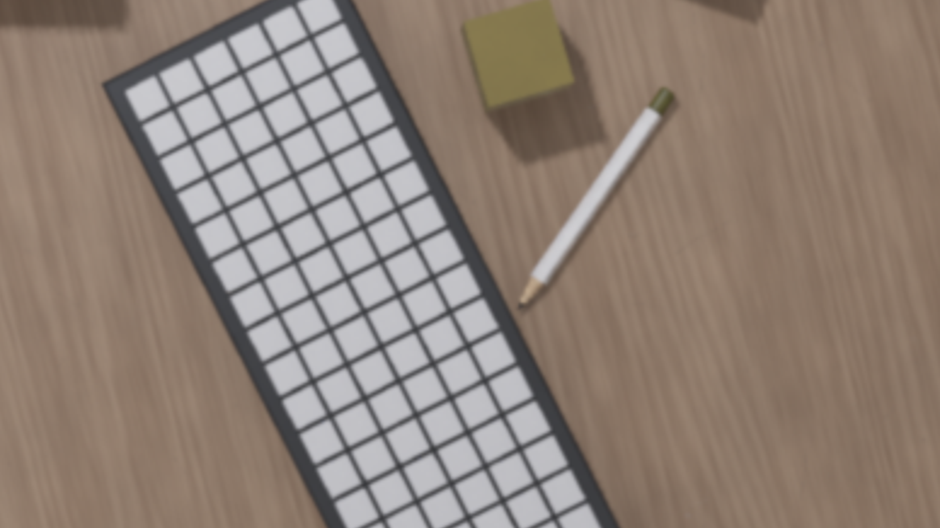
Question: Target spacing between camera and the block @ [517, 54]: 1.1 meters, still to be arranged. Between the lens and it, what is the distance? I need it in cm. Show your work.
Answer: True span ≈ 4.3 cm
Endpoints: (473, 67), (559, 42)
Span in the image = √((559 − 473)² + (67 − 42)²) = 90 px
Focal length ≈ 3400 px
Depth = focal length × true span / span in the image = 3400 × 4.3 / 90 = 162.4 cm
